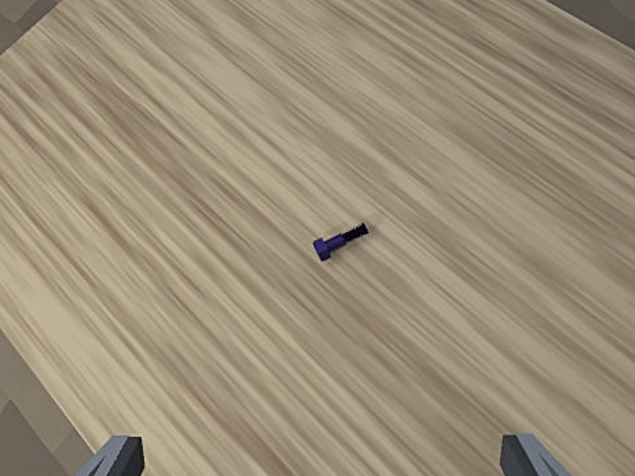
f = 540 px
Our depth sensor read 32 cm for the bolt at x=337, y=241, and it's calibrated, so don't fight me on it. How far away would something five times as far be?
160 cm
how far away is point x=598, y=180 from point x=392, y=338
15.1 cm
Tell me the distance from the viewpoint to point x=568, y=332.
28.9 cm
